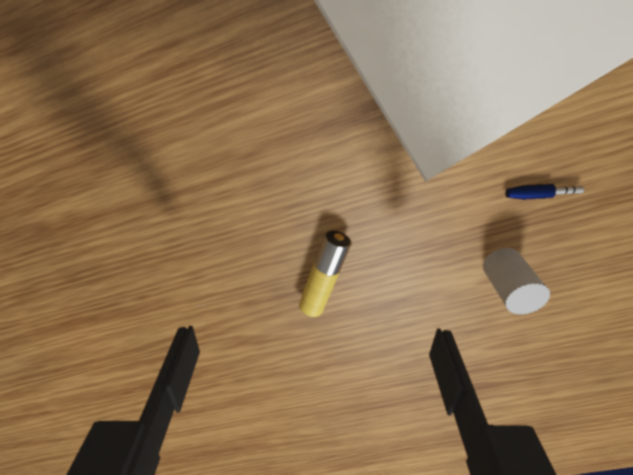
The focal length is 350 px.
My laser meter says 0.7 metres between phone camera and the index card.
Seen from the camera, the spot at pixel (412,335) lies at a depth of 0.22 metres.
